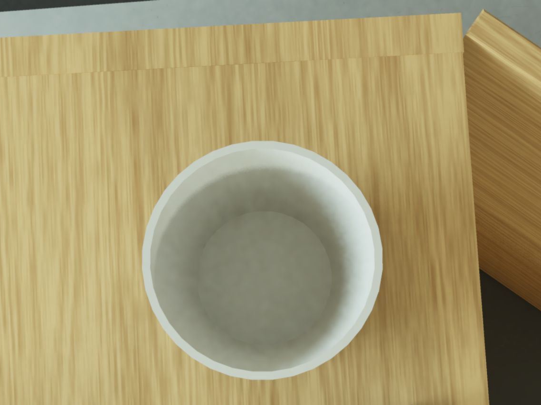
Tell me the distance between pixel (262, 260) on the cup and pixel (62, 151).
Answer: 9.8 centimetres.
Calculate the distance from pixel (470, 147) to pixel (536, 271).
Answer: 21.6 centimetres.
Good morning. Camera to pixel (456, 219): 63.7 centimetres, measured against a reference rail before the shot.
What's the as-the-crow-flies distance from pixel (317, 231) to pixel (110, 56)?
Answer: 11.8 centimetres.
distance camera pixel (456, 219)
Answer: 63.7 centimetres.
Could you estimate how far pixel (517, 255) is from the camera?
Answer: 100.7 centimetres.
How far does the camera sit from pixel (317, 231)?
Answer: 62.7 centimetres.
